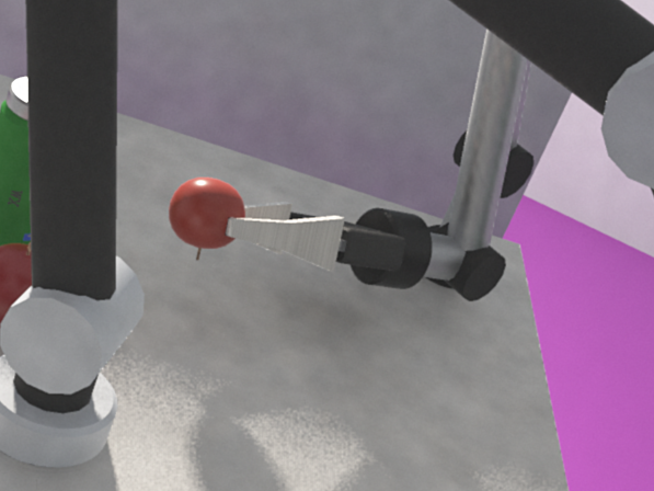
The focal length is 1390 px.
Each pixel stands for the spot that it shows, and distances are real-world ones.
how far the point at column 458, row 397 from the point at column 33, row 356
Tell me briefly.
It's about 16.7 inches.

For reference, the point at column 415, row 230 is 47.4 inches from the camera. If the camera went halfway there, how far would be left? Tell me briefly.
That would be 23.7 inches.

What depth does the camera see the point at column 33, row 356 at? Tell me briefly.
35.8 inches from the camera.

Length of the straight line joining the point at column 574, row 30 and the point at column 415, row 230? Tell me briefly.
Straight line: 19.1 inches.

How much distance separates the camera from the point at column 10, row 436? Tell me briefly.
It's 36.7 inches away.

